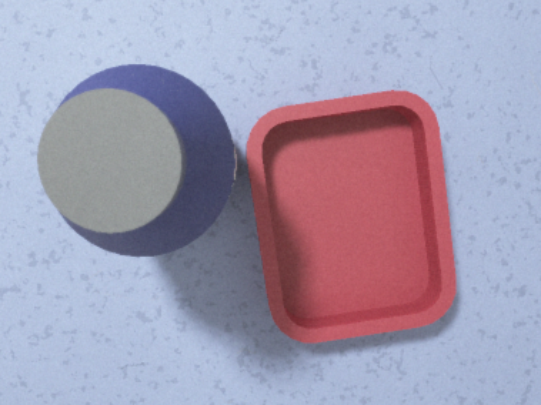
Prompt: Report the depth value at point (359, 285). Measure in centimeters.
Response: Estimated at 26 centimetres.

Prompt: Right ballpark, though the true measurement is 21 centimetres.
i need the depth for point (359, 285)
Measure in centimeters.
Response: It's 21 centimetres, as stated.

